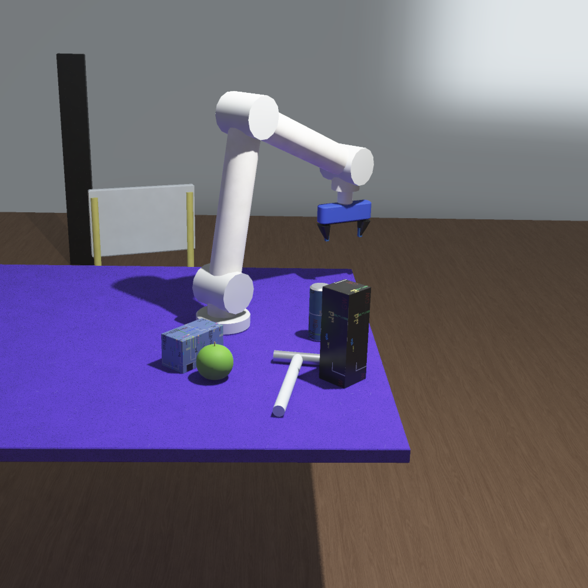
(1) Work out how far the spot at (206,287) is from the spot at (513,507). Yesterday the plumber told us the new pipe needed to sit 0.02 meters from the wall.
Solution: 1.41 meters.
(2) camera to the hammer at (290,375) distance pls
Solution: 1.78 meters.
